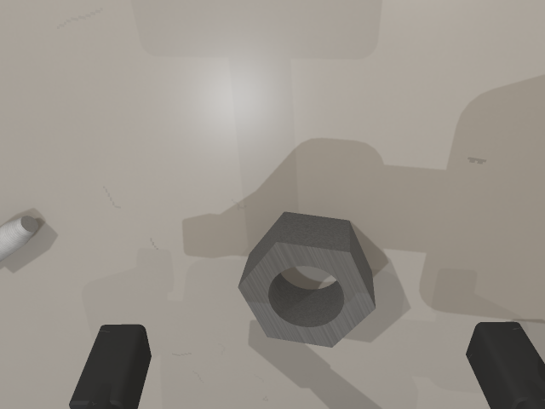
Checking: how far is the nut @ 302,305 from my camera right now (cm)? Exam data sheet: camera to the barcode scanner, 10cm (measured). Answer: 13.2 centimeters
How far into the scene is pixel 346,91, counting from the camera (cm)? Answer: 11 centimeters
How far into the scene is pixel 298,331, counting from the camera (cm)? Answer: 12.5 centimeters
